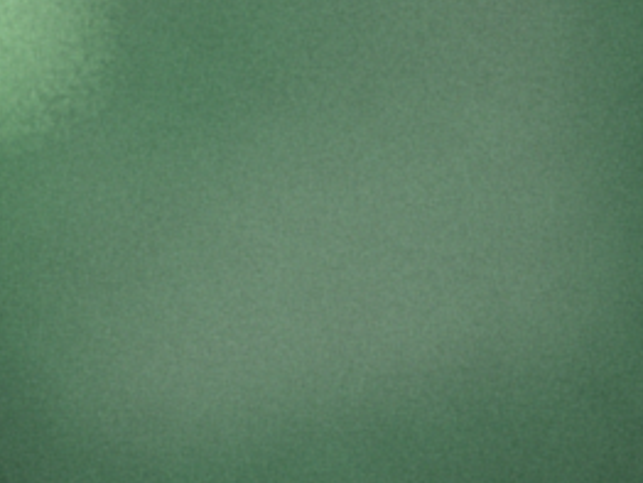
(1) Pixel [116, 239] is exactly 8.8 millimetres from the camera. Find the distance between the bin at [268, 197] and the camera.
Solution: around 140 millimetres
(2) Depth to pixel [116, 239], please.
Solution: About 140 millimetres, going by the photo. Is 8.8 millimetres a typo?
